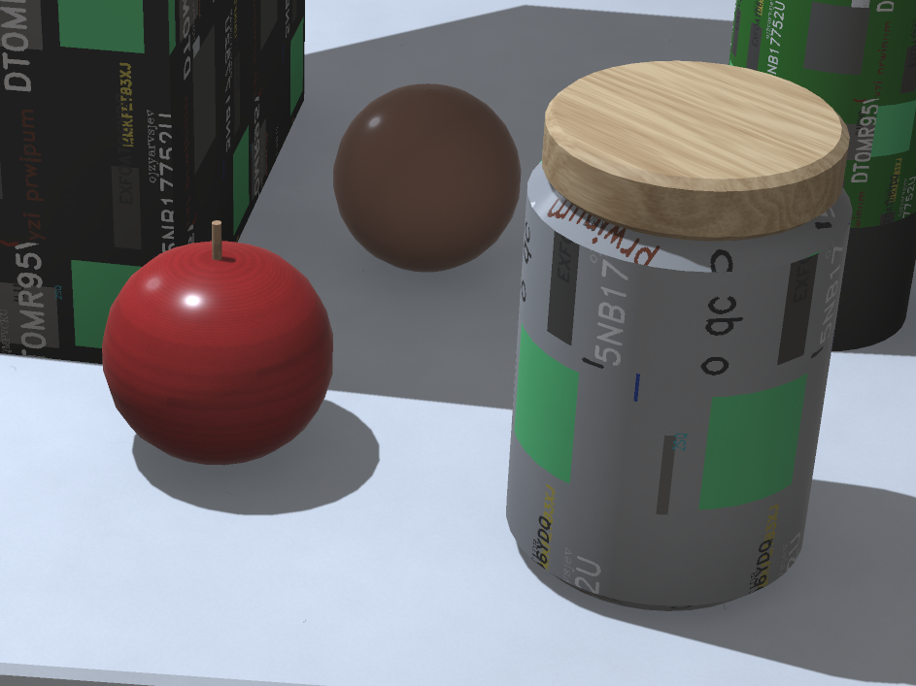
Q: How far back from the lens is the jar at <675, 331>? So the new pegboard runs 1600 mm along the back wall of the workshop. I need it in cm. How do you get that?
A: True size ≈ 7.2 cm
Endpoints: (518, 313), (830, 357)
Apparent size = √((830 - 518)² + (357 - 313)²) = 315 px
Focal length ≈ 2260 px
Depth = focal length · true size / apparent size = 2260 · 7.2 / 315 = 51.7 cm
